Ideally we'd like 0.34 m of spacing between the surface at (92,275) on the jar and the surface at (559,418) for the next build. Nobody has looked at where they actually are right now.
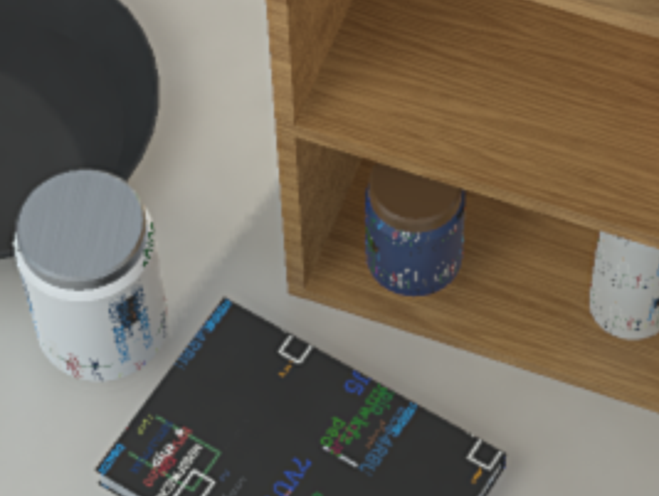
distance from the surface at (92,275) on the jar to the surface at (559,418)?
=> About 0.31 m
